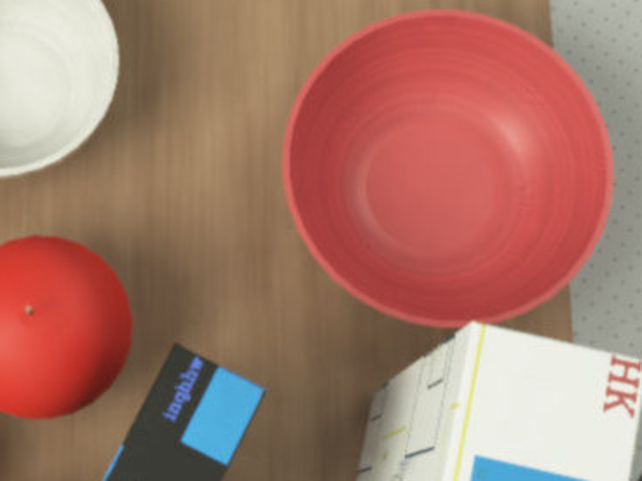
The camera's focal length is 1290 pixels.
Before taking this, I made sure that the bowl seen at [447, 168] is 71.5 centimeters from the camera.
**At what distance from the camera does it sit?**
71.5 centimeters

